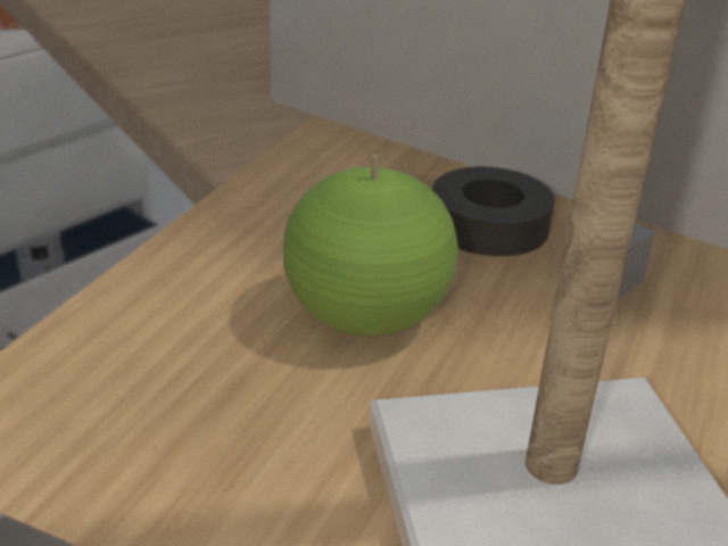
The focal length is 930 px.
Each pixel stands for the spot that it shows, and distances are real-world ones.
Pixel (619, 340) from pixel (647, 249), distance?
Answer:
Roughly 5.5 cm.
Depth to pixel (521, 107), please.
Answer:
51.2 cm.
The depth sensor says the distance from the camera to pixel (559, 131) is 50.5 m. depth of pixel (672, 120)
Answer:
Roughly 46.5 cm from the viewpoint.
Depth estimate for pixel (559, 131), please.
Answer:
About 50.5 cm, going by the photo. Is 50.5 m a typo?
